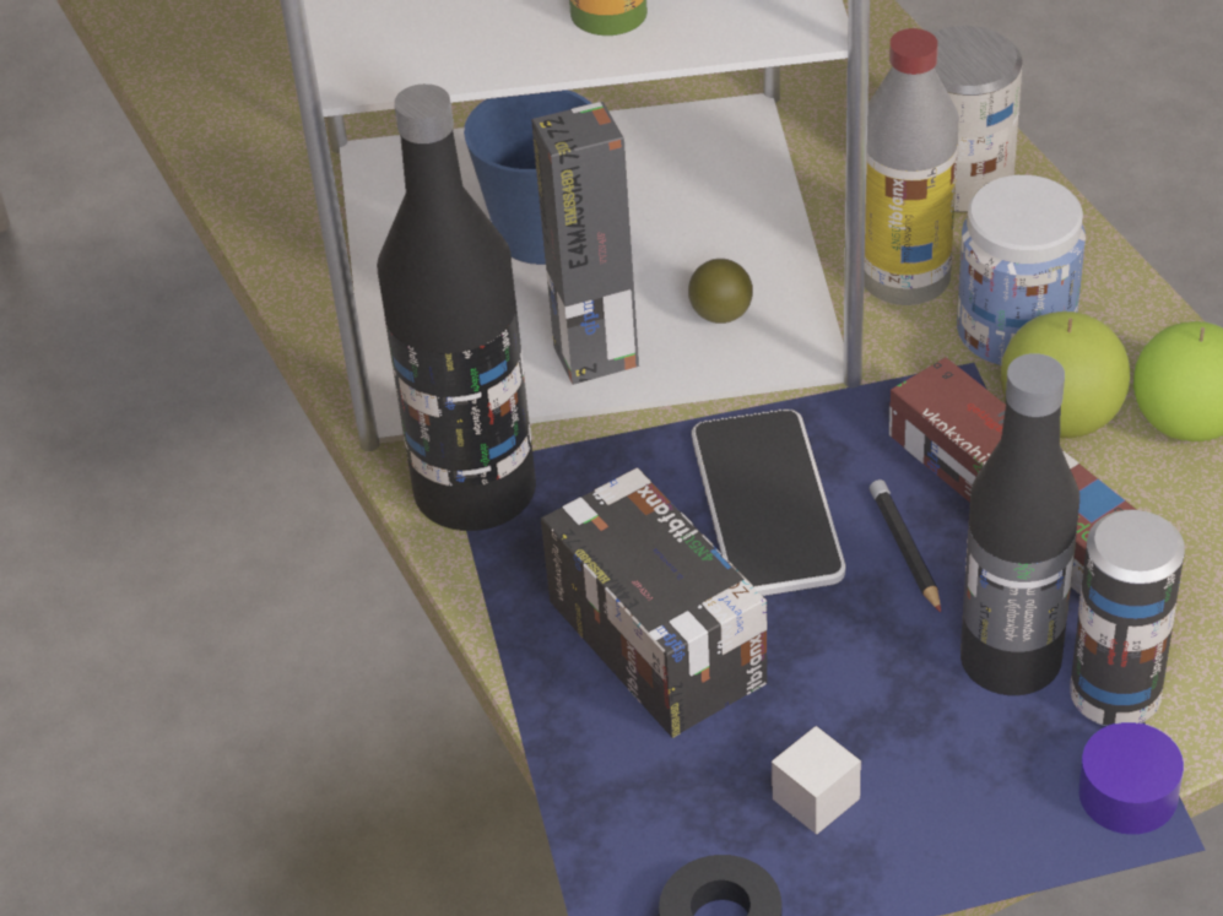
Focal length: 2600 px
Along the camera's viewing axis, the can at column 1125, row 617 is 1.42 m out.
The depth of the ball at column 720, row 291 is 1.68 m.
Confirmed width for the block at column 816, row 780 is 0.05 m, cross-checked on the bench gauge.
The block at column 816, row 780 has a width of 0.05 m.
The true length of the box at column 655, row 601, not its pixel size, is 0.16 m.
